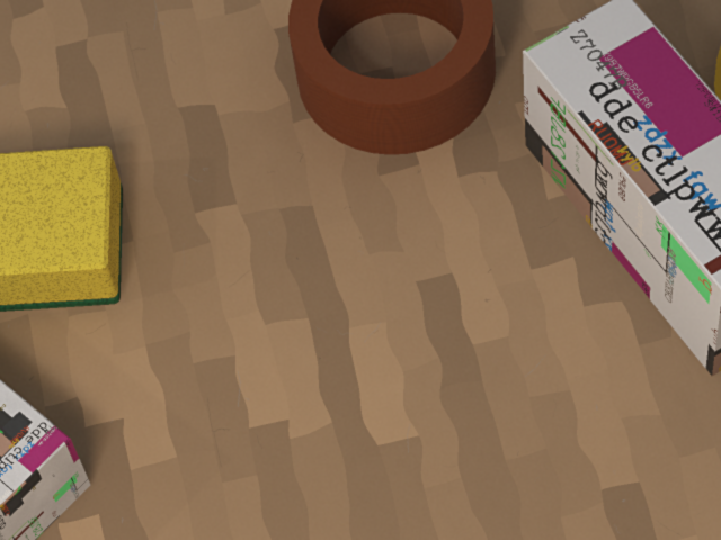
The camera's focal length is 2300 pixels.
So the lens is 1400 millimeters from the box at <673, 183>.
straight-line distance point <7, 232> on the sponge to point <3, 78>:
168 millimeters
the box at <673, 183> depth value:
1400 millimeters
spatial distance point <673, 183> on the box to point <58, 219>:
398 millimeters
